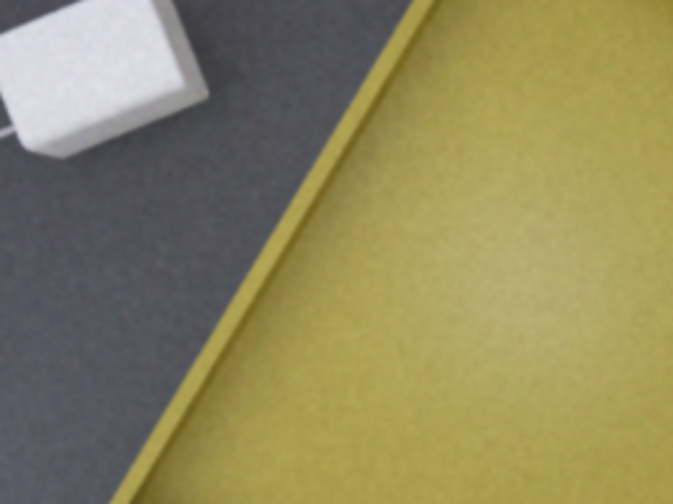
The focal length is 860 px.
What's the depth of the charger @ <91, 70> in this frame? 23 centimeters.
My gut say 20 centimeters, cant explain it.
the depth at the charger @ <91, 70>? 23 centimeters.
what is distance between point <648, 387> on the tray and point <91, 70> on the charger 17 centimeters.
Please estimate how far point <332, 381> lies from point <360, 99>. 8 centimeters.
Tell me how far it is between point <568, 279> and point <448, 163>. 5 centimeters.
